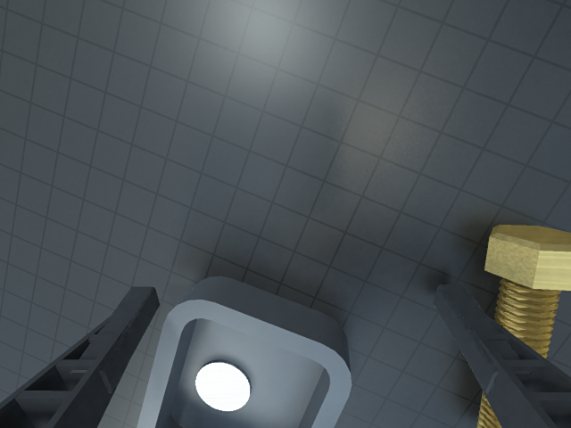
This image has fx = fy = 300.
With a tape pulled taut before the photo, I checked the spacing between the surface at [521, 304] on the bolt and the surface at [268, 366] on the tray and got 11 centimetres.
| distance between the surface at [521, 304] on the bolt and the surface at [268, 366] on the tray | 11 centimetres |
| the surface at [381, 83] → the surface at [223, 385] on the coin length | 15.7 centimetres |
